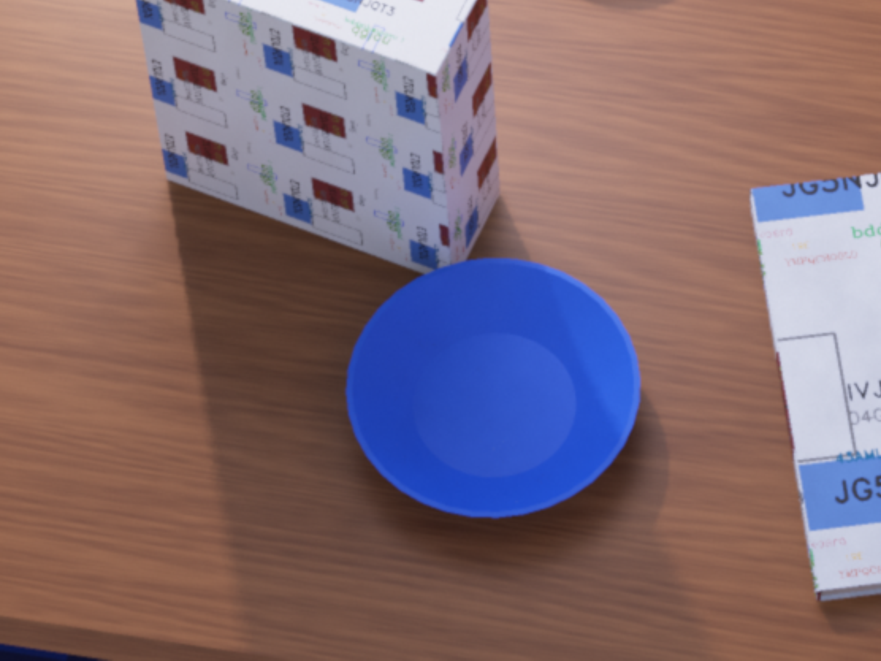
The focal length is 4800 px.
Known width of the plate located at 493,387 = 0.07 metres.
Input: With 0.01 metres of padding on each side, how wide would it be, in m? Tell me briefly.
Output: That would be 0.09 metres.
